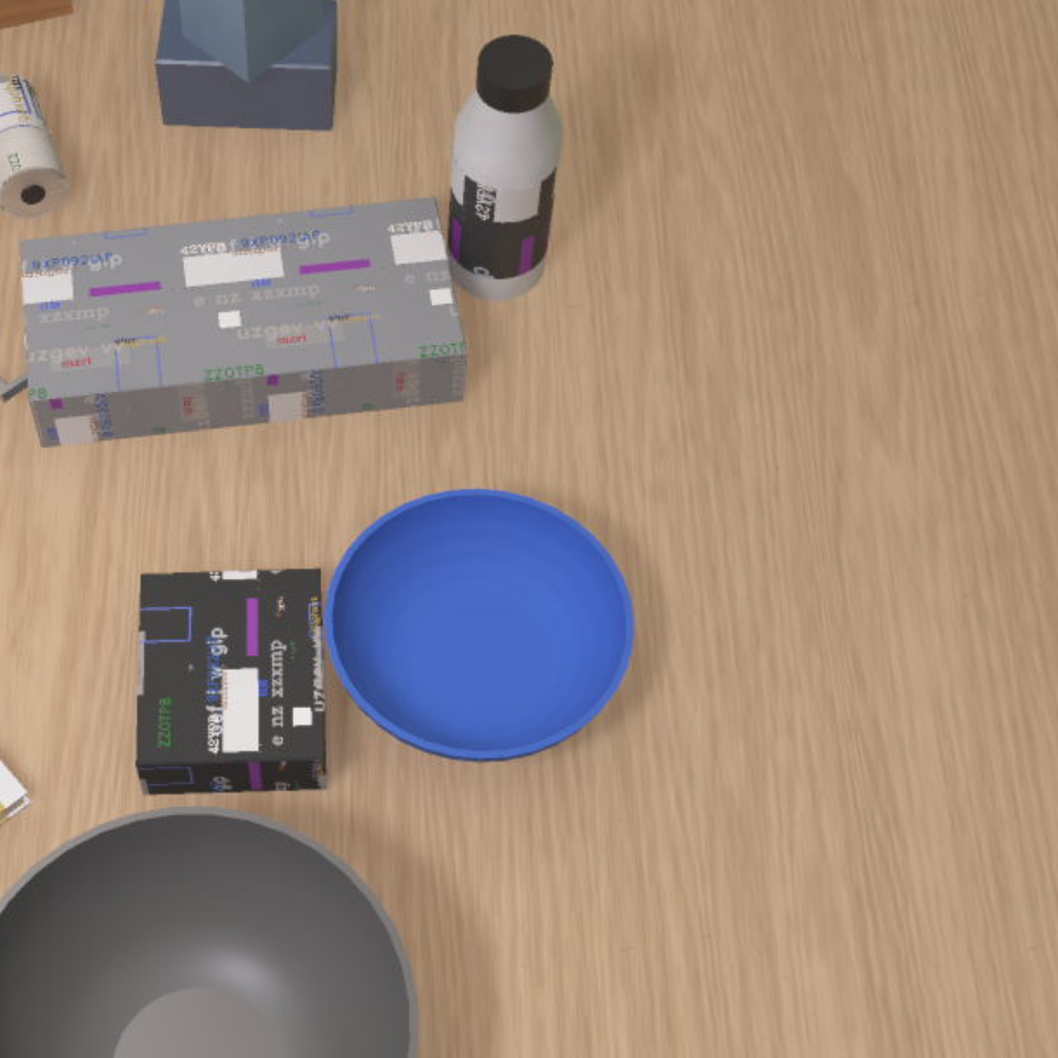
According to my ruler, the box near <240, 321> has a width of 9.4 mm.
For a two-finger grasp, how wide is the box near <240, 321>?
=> It looks closer to 9.4 centimeters, so I'd double-check that 9.4 mm.
